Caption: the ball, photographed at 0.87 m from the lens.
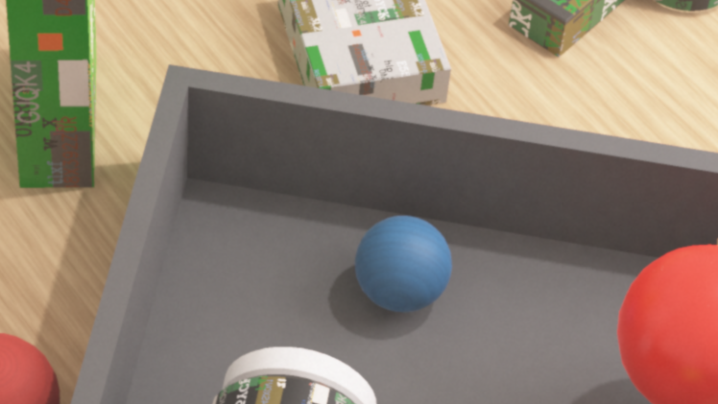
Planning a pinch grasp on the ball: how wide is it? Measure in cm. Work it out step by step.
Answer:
Distance from the camera = 87.0 cm (as stated)
Endpoints: (360, 285), (446, 242)
Span in the image = √((446 − 360)² + (285 − 242)²) = 96 px
Focal length ≈ 2290 px
Real span = distance from the camera × span in the image / focal length = 87.0 × 96 / 2290 = 3.6 cm
